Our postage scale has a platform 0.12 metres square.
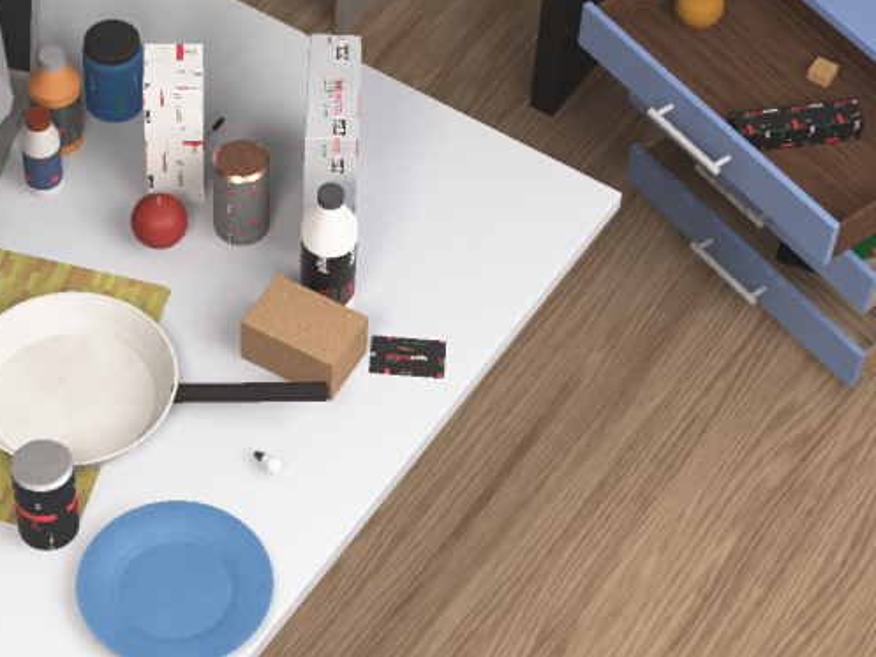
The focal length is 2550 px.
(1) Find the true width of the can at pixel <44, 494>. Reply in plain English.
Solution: Close to 0.06 metres.
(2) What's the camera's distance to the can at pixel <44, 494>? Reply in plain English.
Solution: About 2.65 metres from the camera.
